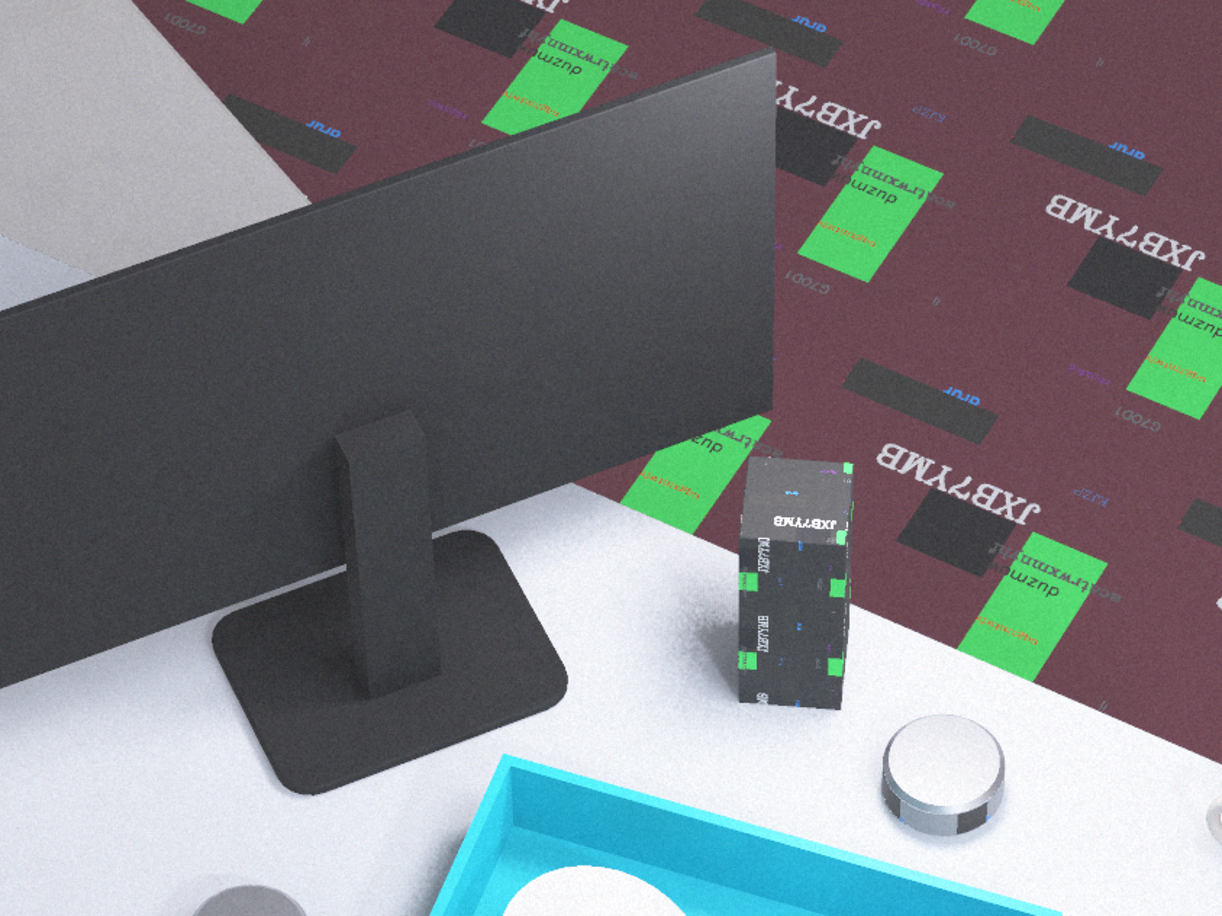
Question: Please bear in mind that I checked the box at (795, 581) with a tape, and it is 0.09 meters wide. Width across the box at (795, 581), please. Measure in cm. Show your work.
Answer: Real size: about 9.0 cm (given)
So the width is 9.0 cm.
